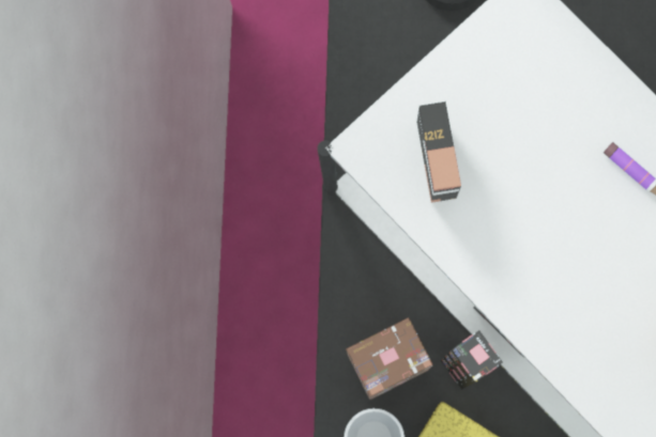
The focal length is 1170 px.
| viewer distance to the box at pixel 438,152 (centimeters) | 118.6 |
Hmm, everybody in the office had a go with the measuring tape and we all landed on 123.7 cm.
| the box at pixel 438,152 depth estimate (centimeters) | 123.7 |
